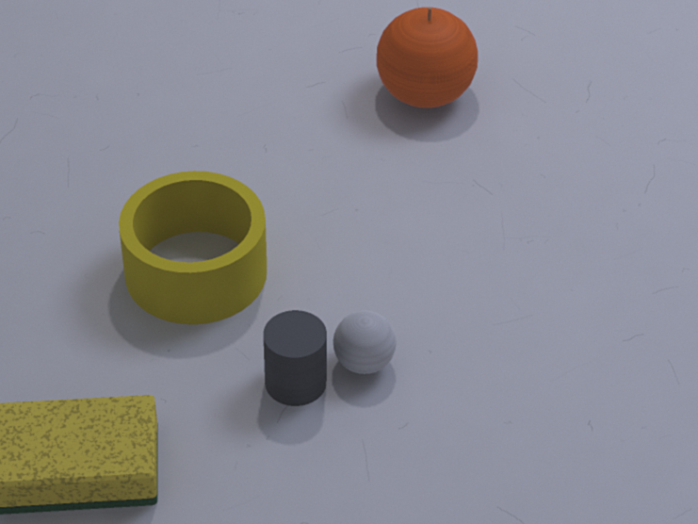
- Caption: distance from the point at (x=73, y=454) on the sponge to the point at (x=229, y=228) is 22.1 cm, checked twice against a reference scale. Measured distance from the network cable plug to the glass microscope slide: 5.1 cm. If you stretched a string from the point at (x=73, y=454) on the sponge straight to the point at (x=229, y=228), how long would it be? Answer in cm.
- 22.1 cm
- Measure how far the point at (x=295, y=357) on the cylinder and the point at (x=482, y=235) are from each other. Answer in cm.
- 20 cm
